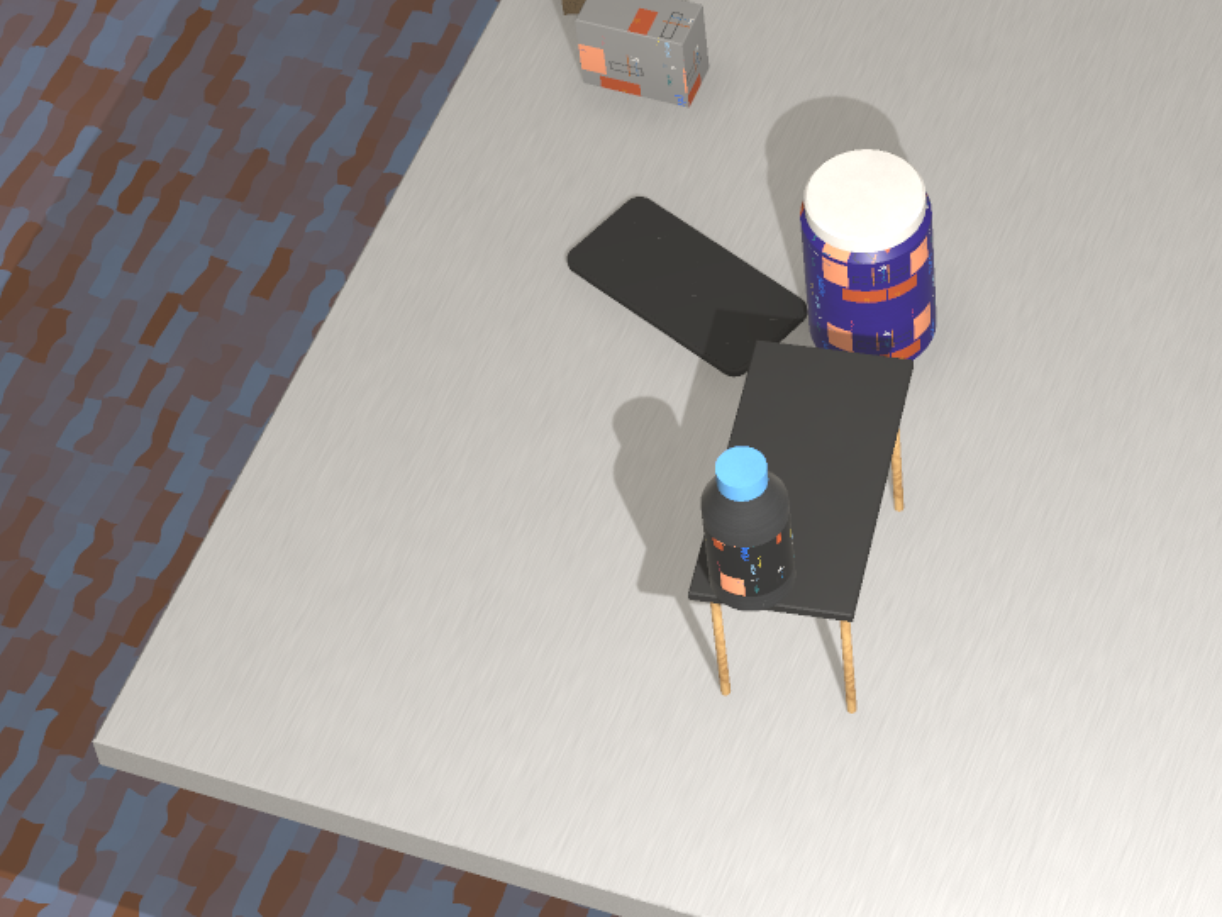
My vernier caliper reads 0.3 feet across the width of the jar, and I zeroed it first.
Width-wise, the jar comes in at 0.3 feet.
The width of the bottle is 0.2 feet.
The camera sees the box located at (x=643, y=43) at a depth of 10.4 feet.
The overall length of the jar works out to 0.5 feet.
